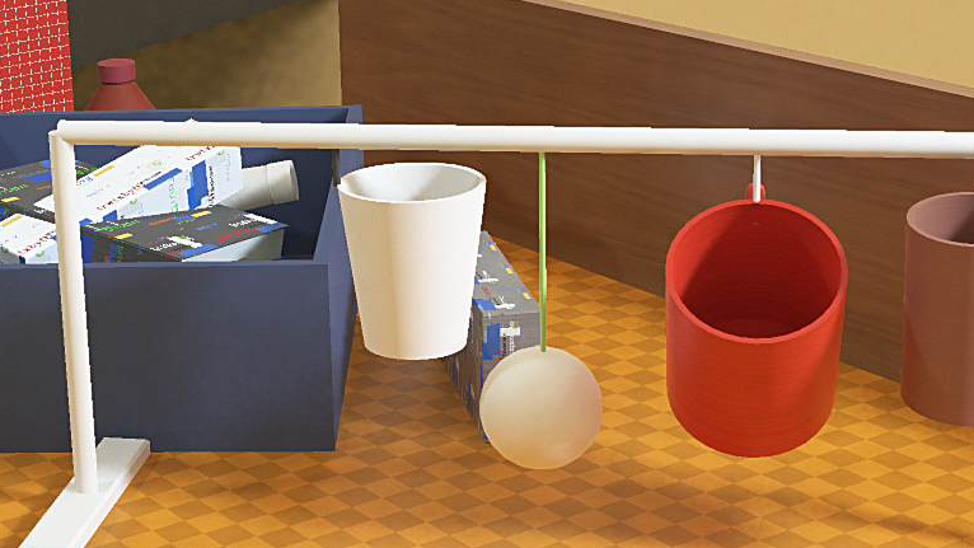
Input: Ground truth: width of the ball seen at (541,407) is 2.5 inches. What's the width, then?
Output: 2.5 inches.
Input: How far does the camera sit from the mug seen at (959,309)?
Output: 41.1 inches.
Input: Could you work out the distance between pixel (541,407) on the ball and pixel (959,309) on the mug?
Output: 8.5 inches.
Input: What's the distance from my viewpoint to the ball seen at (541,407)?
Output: 44.8 inches.
